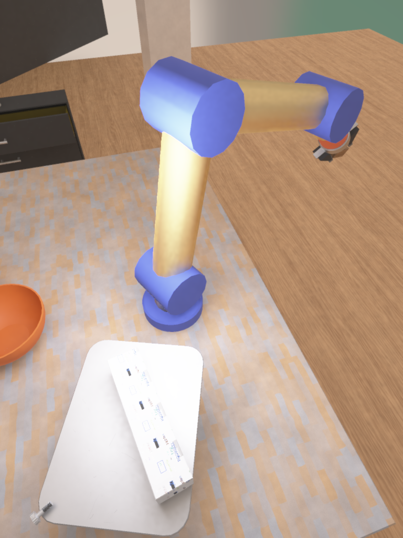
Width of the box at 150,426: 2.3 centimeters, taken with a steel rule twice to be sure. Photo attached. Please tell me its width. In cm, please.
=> 2.3
